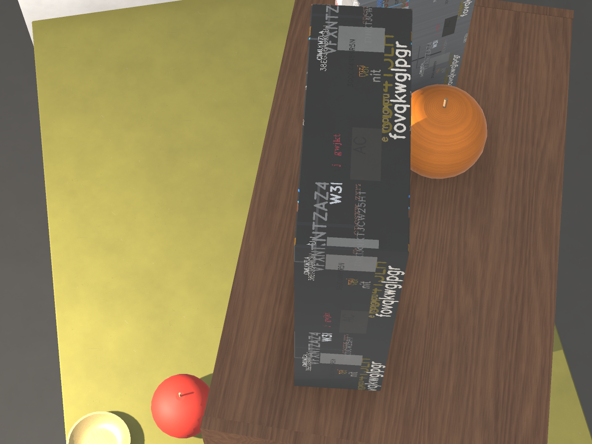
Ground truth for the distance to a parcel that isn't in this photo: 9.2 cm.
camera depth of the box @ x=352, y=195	59.6 cm.
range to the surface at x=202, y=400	137.8 cm.
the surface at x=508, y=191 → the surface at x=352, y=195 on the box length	29.4 cm.
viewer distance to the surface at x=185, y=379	139 cm.
